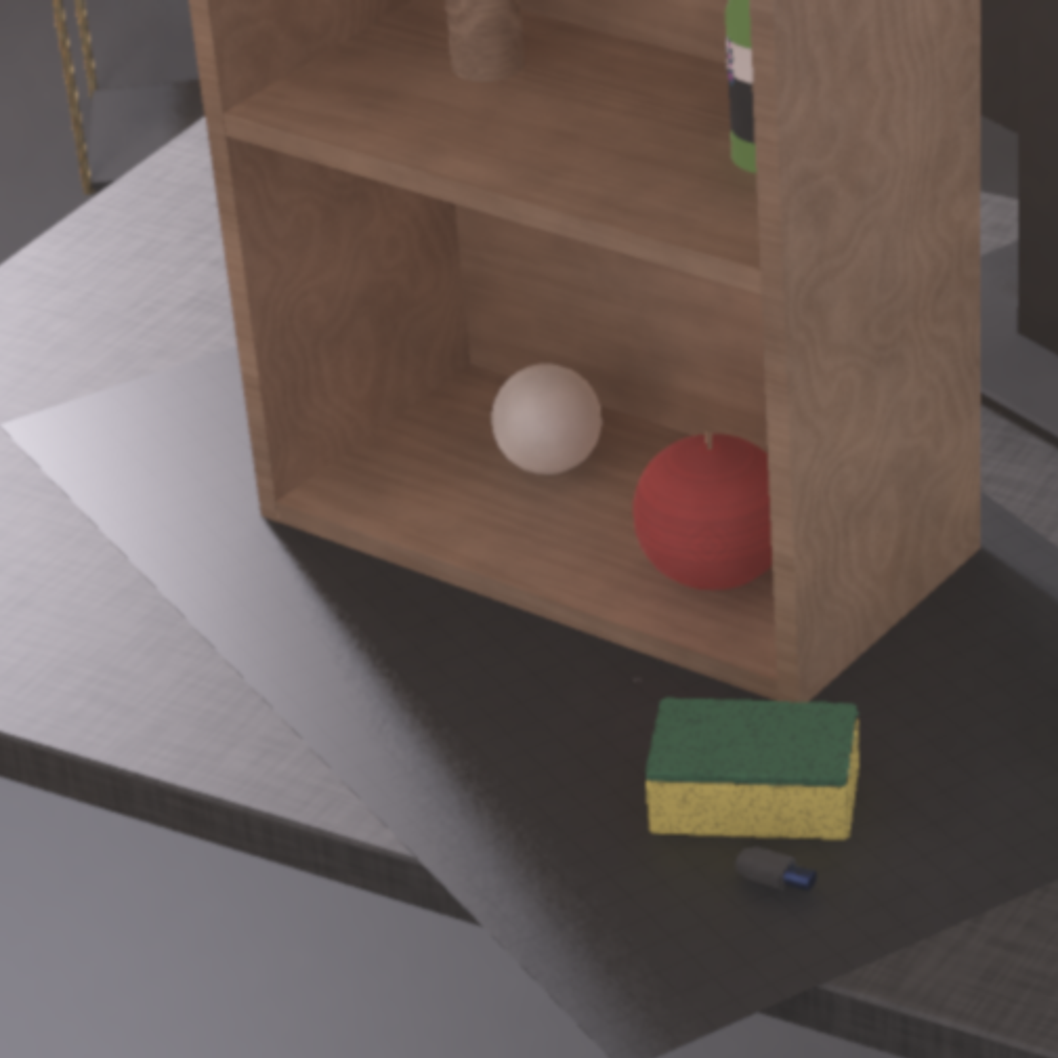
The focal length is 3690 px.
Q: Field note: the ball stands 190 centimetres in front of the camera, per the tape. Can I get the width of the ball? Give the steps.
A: Depth ~ 190.0 cm (as stated)
Opposite edges: (494, 419), (599, 419)
Span in the image = 599 - 494 = 105 px
Actual span = depth * span in the image / focal length = 190.0 * 105 / 3690 = 5.4 cm
